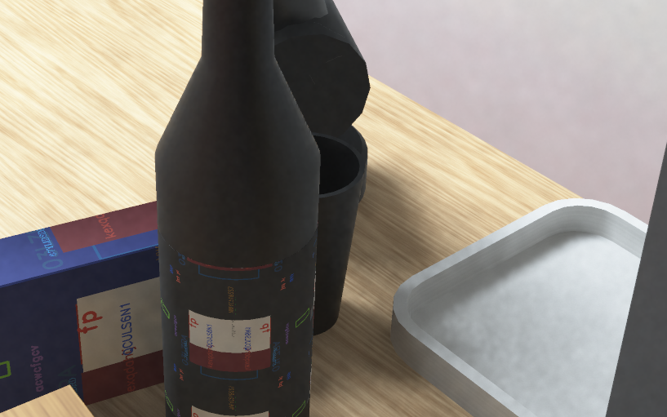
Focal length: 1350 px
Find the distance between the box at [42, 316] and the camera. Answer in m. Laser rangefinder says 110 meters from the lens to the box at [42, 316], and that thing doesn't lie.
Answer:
I think there's been a mix-up: it looks like 0.694 meters, not 110 meters.
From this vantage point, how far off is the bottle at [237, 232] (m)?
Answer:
Approx. 0.597 meters
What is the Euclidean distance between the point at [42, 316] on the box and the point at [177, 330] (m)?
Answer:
Approx. 0.089 meters
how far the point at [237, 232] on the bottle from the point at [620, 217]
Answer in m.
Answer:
Approx. 0.353 meters
